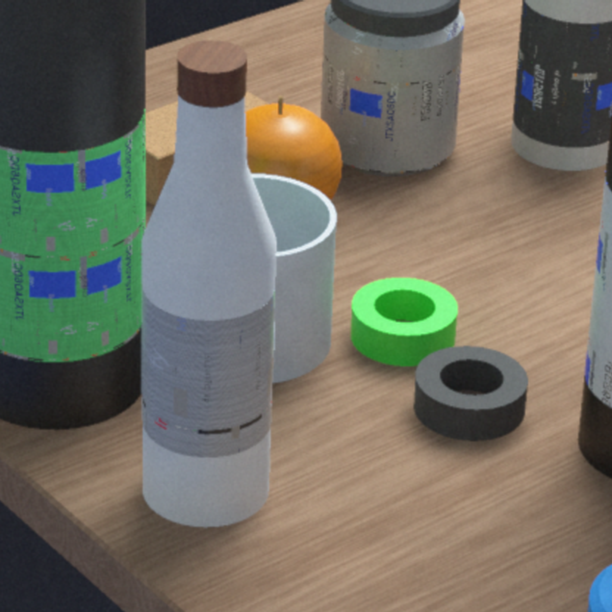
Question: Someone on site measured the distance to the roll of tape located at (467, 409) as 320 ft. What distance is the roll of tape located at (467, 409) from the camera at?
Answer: 320 ft can't be right. It looks like about 4.5 ft.

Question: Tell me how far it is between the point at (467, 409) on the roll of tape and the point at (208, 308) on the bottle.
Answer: Approximately 0.6 ft.

